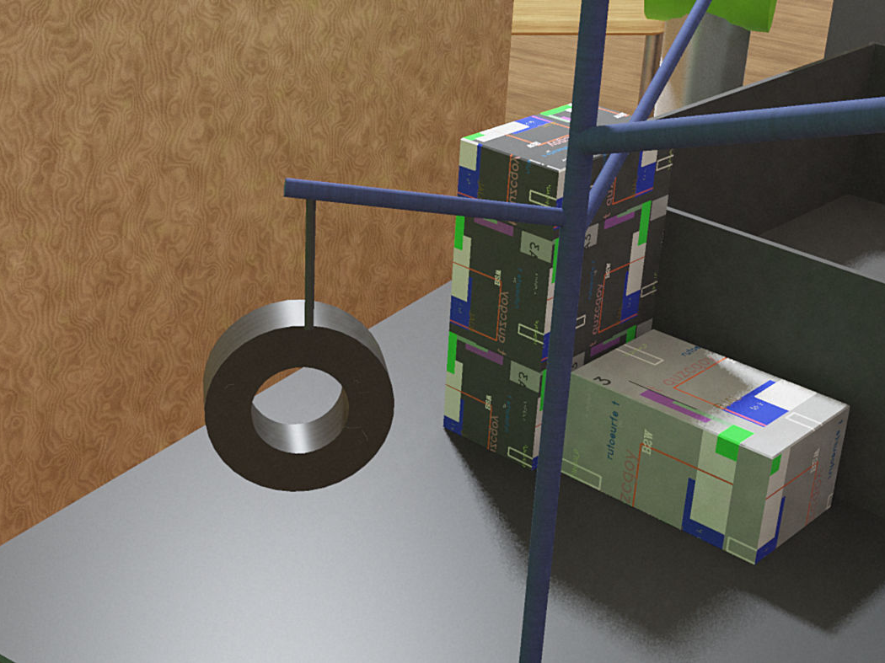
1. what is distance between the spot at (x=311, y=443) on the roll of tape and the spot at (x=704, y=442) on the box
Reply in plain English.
The direct distance between the spot at (x=311, y=443) on the roll of tape and the spot at (x=704, y=442) on the box works out to 269 mm.
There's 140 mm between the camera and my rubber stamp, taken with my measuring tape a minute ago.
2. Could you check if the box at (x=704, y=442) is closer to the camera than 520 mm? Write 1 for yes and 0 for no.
0
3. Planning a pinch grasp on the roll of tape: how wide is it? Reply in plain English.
For the roll of tape, the width is 61 mm.
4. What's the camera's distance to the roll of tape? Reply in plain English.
The range from the camera to the roll of tape is 503 mm.
